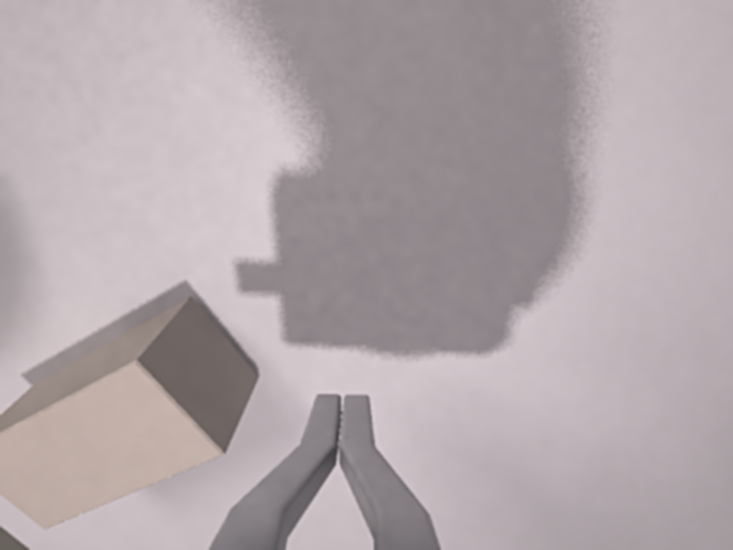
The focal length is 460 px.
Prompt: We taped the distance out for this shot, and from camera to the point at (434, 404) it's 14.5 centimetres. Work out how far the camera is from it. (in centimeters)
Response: 14.5

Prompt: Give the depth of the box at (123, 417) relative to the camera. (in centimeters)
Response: 11.4

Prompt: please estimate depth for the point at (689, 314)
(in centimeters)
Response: 12.5

